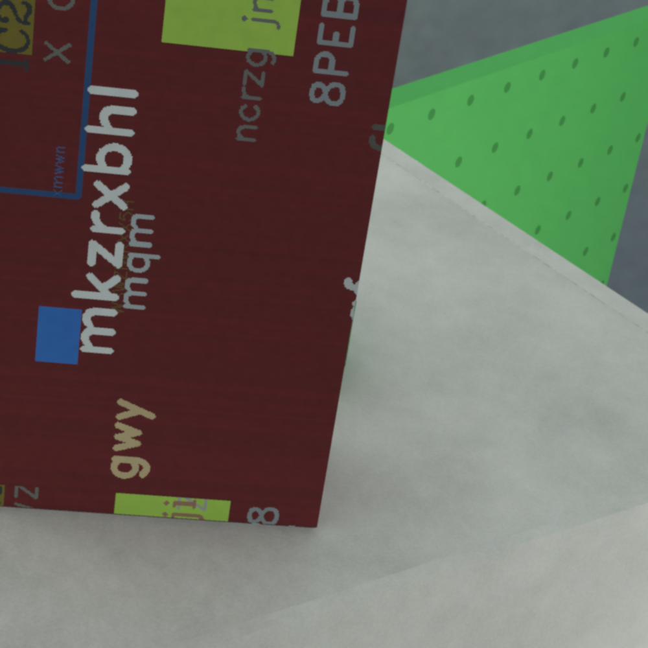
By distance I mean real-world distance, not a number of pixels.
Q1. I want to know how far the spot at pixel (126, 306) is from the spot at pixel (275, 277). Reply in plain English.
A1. About 36 mm, straight-line.

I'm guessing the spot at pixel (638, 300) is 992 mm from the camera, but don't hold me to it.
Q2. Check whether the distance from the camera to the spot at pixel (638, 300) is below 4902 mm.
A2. yep

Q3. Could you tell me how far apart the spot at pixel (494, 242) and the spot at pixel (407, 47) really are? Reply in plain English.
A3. They're about 2368 mm apart.

